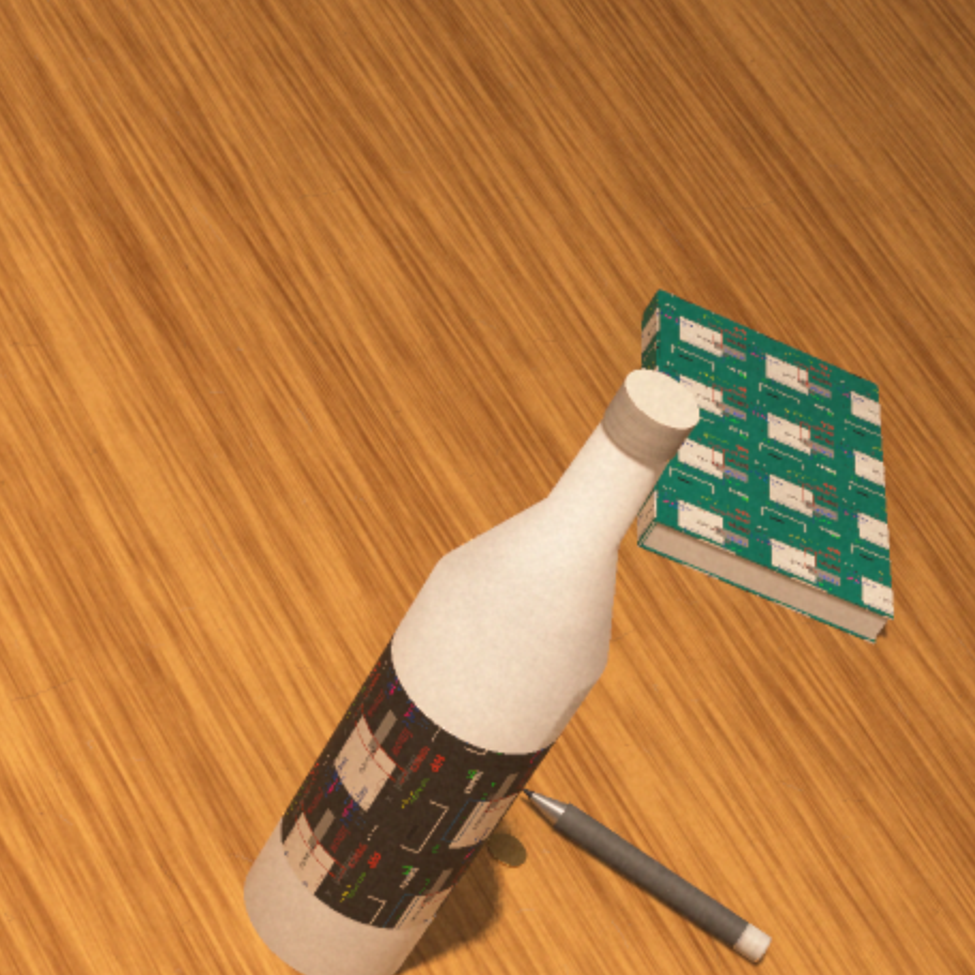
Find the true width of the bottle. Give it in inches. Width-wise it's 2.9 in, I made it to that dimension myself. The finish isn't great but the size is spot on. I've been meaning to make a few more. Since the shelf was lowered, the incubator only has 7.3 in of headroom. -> 2.9 in
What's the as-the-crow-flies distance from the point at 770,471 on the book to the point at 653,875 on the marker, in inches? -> 13 in
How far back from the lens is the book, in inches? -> 63 in
